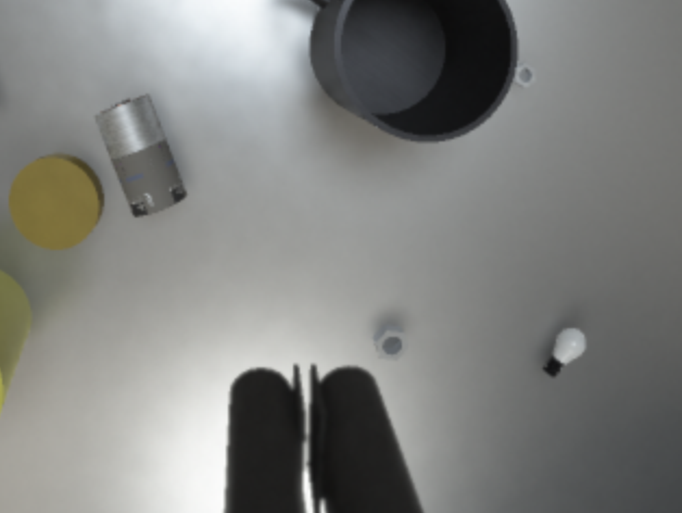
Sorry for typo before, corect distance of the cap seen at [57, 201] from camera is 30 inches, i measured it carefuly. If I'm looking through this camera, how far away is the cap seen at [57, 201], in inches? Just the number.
30
